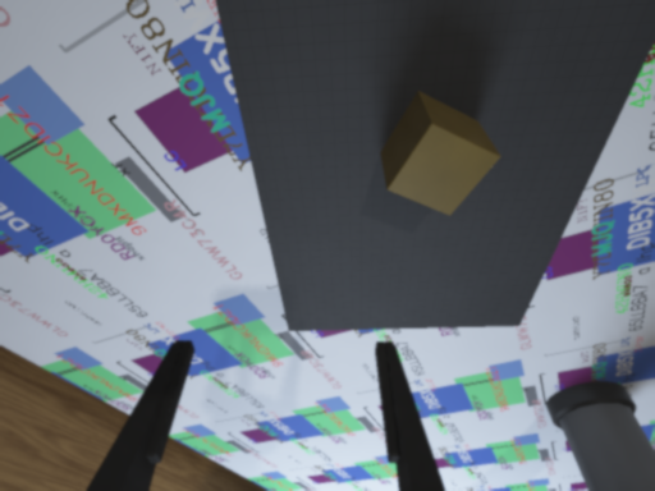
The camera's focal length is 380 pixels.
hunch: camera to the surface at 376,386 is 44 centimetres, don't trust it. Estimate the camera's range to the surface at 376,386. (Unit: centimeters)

45.1 centimetres

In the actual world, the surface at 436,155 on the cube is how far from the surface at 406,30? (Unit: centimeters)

6.6 centimetres

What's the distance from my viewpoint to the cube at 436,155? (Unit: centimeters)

19.3 centimetres

